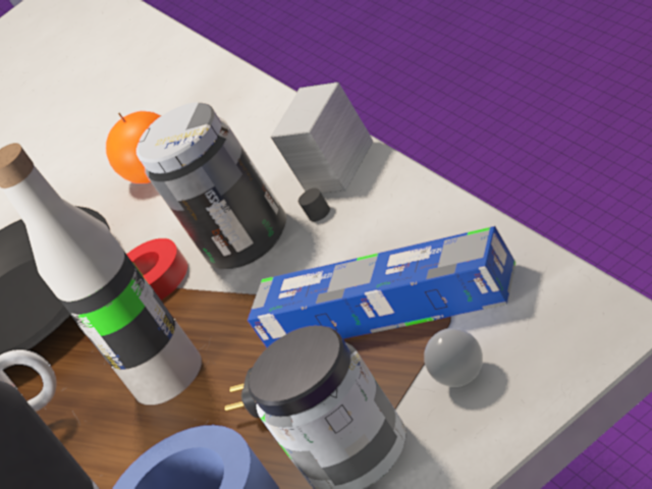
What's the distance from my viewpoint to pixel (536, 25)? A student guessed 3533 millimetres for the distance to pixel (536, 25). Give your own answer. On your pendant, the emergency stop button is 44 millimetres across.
~3009 millimetres.
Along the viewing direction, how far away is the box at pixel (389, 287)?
~1281 millimetres.
